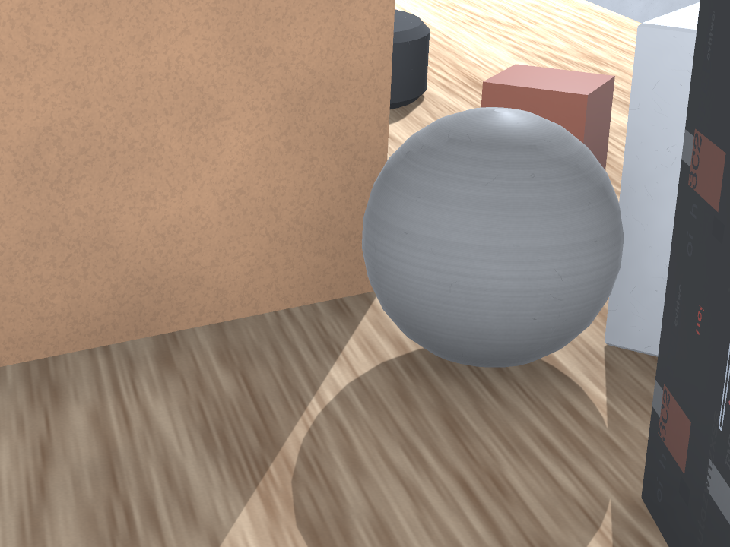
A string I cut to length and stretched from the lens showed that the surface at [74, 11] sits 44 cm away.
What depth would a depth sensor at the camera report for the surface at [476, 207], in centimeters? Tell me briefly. The depth is 43.1 centimetres.
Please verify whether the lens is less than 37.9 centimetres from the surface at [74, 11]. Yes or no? no
